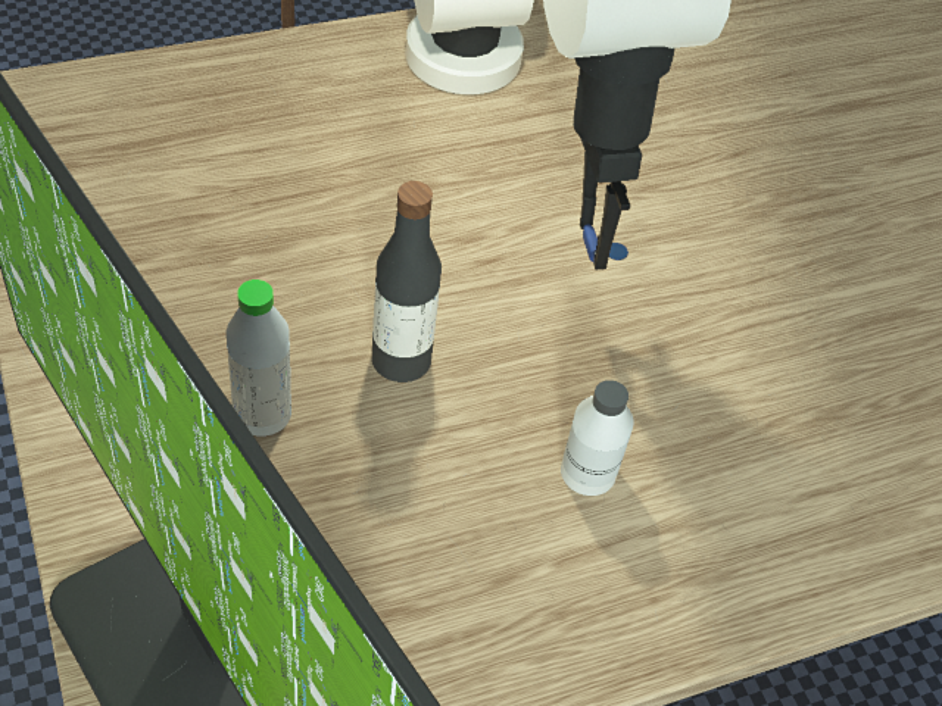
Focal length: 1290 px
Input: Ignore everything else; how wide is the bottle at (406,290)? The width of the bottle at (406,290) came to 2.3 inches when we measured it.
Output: 2.3 inches
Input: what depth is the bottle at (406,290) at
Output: The depth is 46.4 inches.
